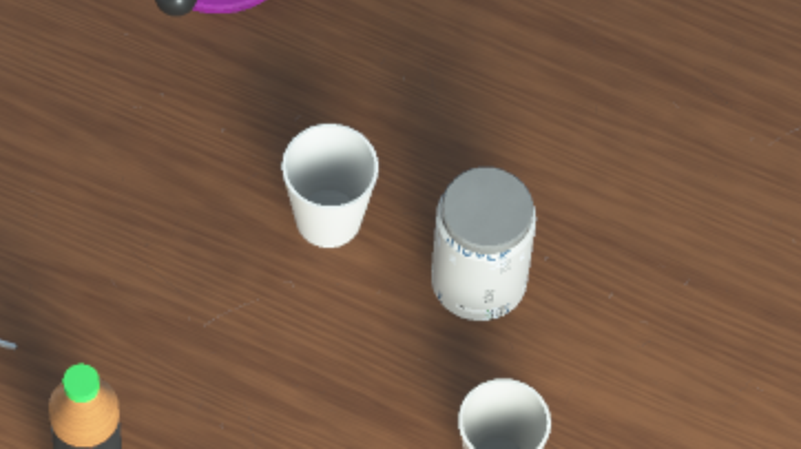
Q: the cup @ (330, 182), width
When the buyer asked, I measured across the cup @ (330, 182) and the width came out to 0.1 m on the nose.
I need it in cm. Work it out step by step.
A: Real size: about 10.0 cm, as given
Answer: 10.0 cm
